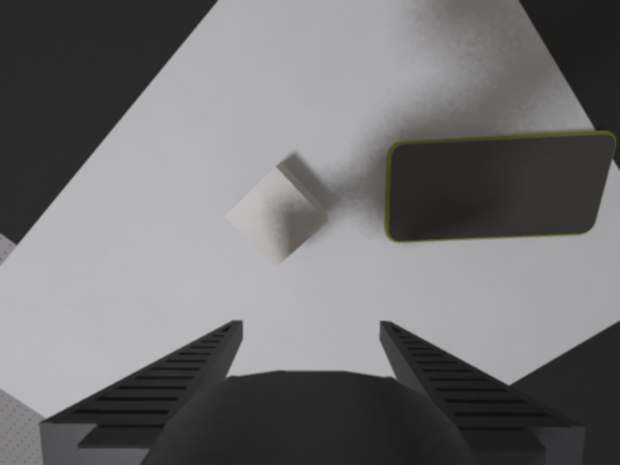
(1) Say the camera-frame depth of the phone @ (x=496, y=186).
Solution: ~20.6 centimetres
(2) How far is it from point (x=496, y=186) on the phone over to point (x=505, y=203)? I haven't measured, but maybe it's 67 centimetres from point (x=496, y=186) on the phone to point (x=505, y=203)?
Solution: ~1.5 centimetres
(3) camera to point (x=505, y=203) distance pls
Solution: ~21 centimetres
